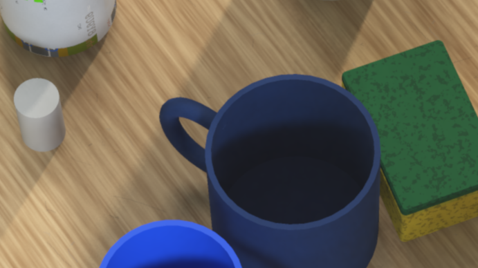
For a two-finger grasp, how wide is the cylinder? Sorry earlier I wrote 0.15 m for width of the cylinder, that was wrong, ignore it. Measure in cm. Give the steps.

Distance: about 141.3 cm
Endpoints: (18, 119), (61, 110)
Size in the image = sqrt((61 - 18)^2 + (119 - 110)^2) = 44 px
Focal length: about 2750 px
True size = distance * size in the image / focal length = 141.3 * 44 / 2750 = 2.3 cm
